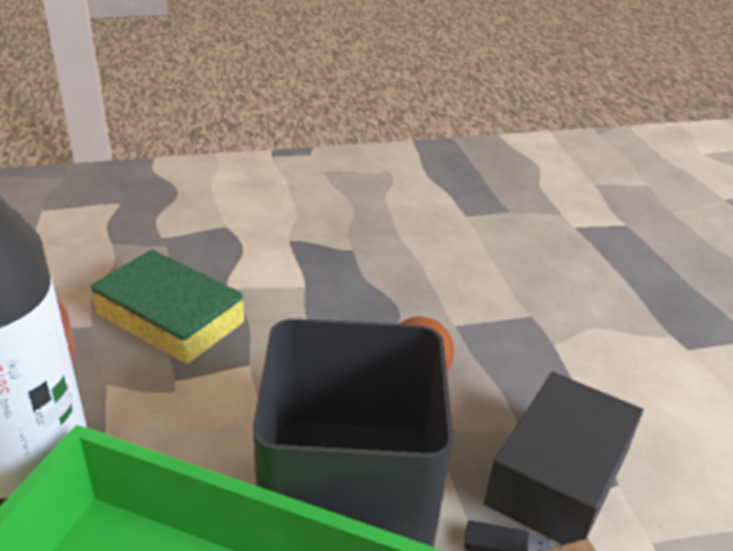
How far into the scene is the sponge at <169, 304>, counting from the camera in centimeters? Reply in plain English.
Along the camera's viewing axis, the sponge at <169, 304> is 52.7 cm out.
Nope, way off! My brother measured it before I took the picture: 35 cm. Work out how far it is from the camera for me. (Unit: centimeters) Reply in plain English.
Along the camera's viewing axis, the sponge at <169, 304> is 35 cm out.
